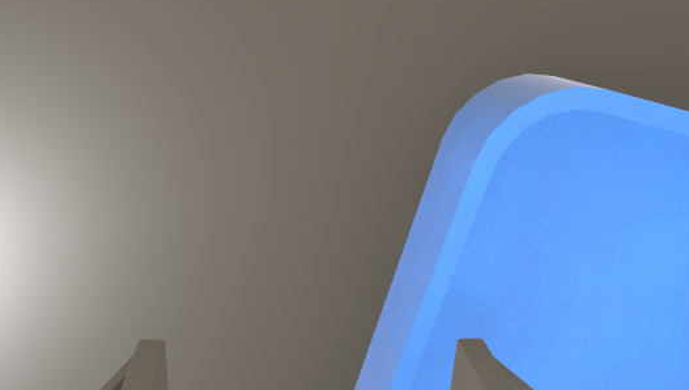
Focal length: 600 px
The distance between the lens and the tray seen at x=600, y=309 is 15.7 centimeters.
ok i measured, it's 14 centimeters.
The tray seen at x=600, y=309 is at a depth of 14 centimeters.
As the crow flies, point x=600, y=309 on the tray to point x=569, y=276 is 1.2 centimeters.
